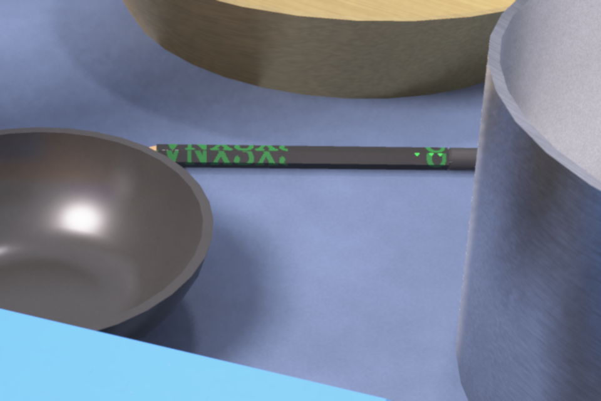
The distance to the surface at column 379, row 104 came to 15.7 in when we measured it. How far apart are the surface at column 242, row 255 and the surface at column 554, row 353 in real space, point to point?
4.2 in
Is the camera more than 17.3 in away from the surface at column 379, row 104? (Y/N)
N.
